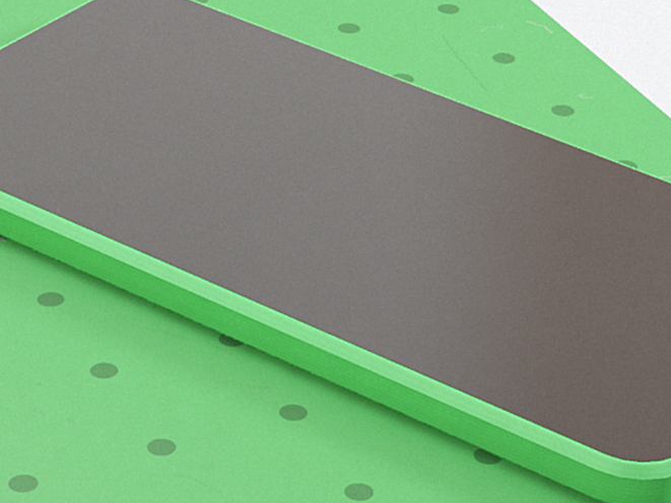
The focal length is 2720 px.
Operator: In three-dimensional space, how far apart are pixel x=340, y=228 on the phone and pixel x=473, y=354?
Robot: 1.6 in
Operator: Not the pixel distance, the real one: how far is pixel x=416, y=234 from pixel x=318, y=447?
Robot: 2 in
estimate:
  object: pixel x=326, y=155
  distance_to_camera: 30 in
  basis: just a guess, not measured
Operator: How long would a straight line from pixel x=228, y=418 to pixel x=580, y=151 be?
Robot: 3.5 in
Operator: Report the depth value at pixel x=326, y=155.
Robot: 17.8 in
